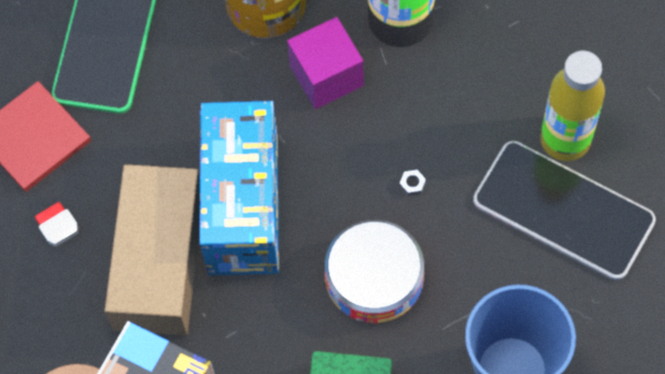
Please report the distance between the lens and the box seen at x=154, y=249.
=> about 144 centimeters
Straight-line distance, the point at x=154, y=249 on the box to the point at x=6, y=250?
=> about 15 centimeters
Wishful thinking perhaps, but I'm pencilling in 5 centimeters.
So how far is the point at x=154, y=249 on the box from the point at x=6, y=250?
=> about 15 centimeters
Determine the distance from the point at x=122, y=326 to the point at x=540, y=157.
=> about 40 centimeters
